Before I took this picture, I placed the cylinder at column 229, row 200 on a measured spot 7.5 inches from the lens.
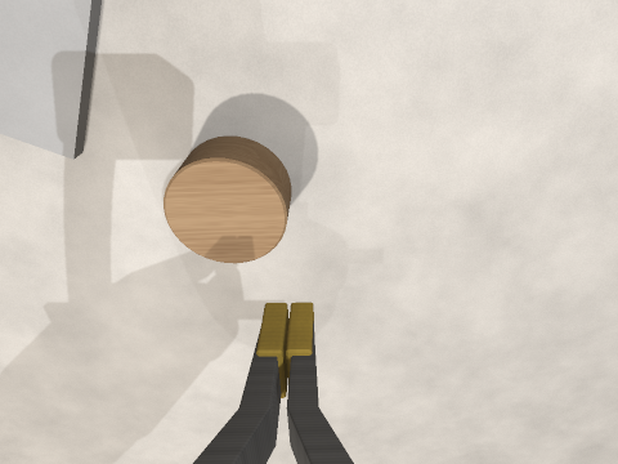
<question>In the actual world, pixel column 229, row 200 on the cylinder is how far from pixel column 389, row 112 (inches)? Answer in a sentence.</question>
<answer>Going straight from pixel column 229, row 200 on the cylinder to pixel column 389, row 112 covers 3.3 inches.</answer>
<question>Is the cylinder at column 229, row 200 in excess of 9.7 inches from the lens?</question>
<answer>Nope.</answer>
